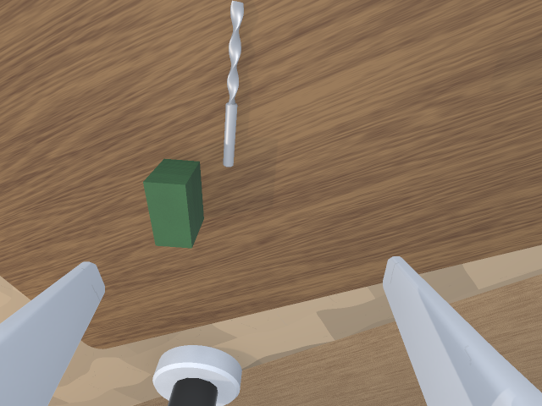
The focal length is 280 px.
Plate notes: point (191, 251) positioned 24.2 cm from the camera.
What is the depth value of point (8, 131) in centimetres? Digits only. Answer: 19
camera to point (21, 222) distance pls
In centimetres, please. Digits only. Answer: 23.1
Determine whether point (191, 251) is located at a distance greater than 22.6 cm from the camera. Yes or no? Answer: Yes
